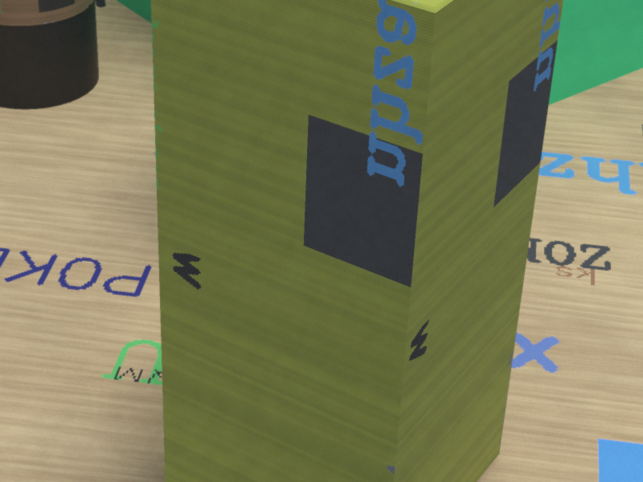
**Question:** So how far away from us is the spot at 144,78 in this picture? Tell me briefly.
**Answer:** It's 26.2 in away.

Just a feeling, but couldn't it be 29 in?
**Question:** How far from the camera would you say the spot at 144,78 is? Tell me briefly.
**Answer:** 26.2 in or so.

